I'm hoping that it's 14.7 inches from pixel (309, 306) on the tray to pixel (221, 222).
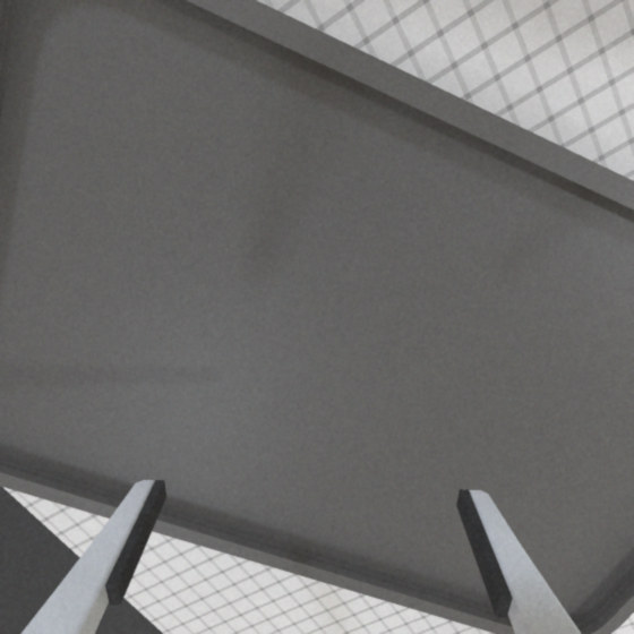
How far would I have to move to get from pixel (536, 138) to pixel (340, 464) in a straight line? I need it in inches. 5.2
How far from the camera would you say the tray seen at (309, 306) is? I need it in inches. 6.1
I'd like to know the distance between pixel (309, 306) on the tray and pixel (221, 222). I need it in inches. 1.6
